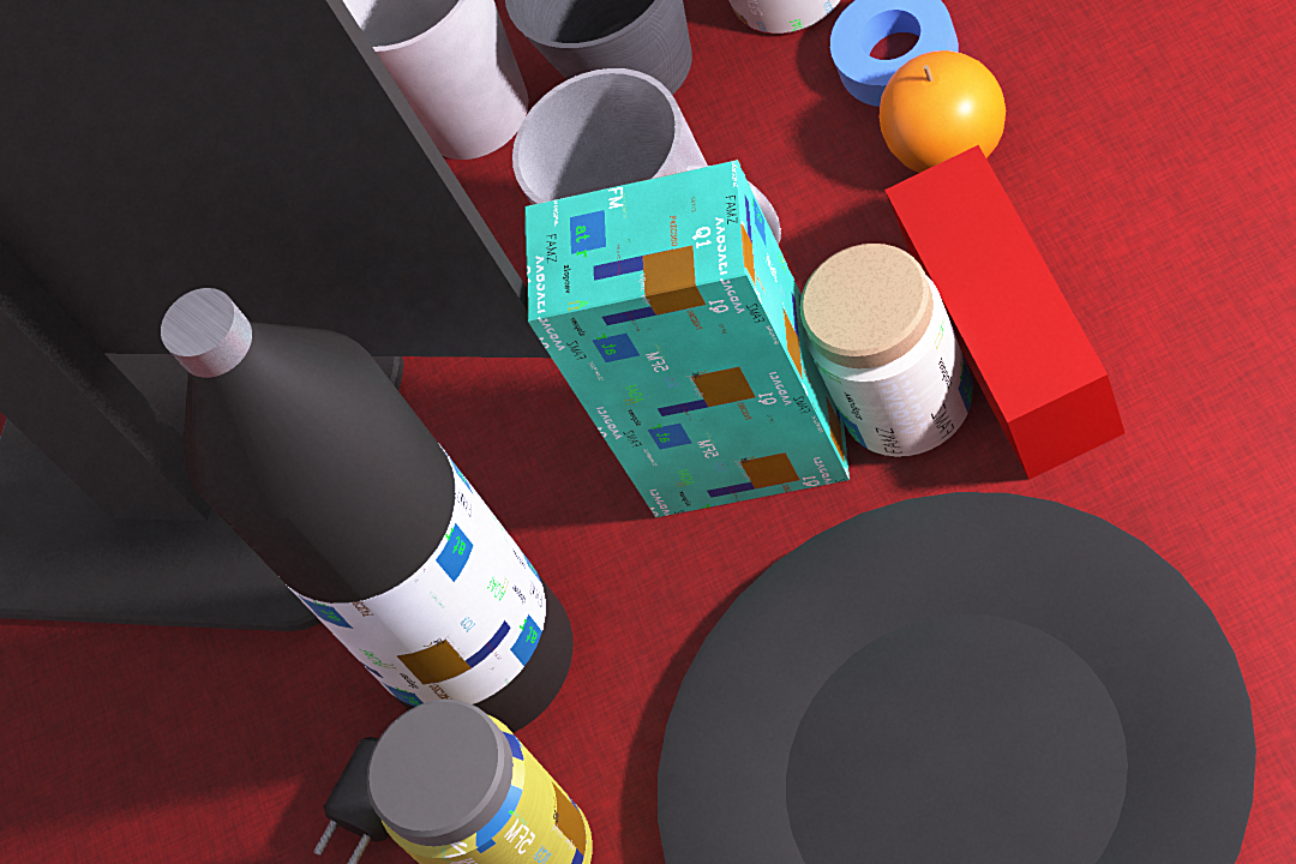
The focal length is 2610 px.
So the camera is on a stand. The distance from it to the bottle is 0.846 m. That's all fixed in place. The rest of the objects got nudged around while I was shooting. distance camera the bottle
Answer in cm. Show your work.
Distance from the camera = 84.6 cm, as given
So the depth is 84.6 cm.
